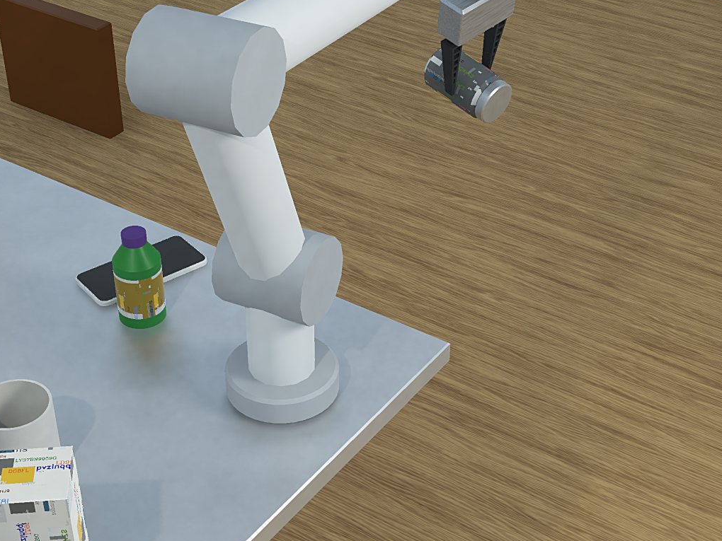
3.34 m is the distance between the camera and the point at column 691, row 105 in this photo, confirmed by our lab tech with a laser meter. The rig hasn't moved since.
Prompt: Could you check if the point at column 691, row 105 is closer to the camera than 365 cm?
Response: yes

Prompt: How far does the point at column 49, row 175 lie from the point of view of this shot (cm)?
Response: 305 cm

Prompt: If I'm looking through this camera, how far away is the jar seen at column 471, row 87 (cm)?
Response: 150 cm

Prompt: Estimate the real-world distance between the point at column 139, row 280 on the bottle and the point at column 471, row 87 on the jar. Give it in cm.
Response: 45 cm

